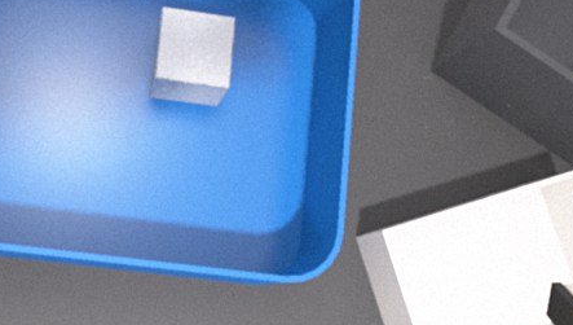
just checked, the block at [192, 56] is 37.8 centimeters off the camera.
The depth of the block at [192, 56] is 37.8 centimeters.
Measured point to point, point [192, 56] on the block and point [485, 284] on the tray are 21.3 centimeters apart.
